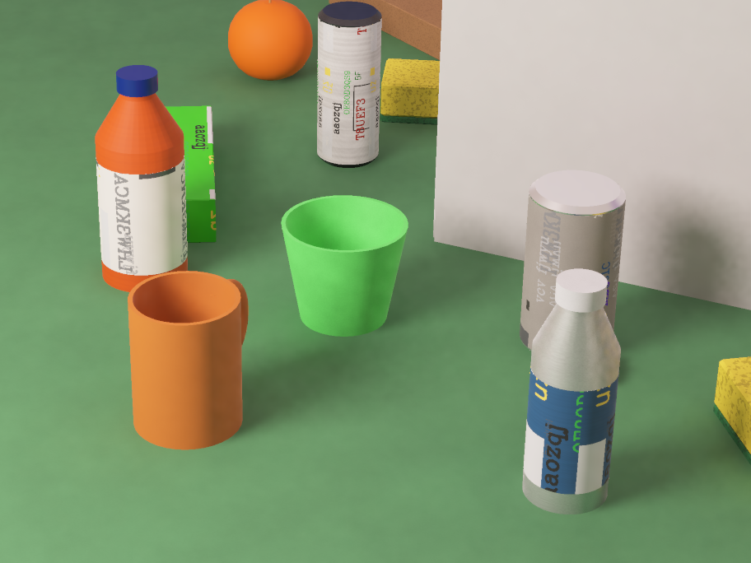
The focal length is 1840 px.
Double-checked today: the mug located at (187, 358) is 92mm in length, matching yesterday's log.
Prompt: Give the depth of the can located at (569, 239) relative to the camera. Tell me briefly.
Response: That's 980mm.

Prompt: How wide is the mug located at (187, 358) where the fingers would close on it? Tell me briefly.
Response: 56mm wide.

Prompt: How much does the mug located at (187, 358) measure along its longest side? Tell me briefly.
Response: The stated value is 92mm.

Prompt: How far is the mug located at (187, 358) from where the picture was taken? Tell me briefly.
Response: 914mm.

